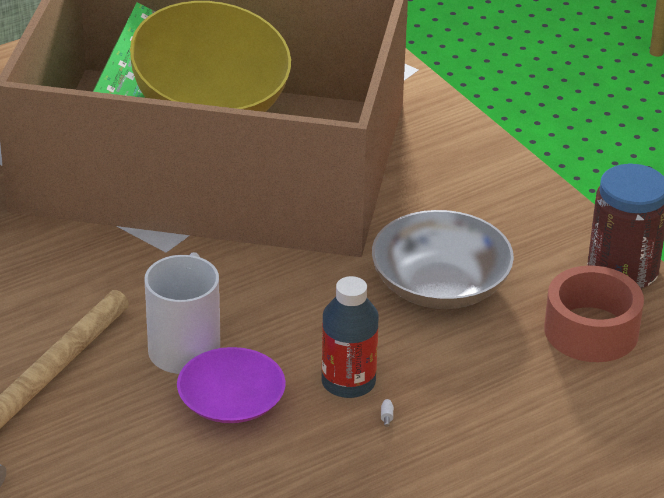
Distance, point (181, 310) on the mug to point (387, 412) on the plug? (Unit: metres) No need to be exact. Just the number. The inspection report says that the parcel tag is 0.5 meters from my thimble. 0.2
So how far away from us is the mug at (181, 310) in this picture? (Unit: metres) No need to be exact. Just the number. 2
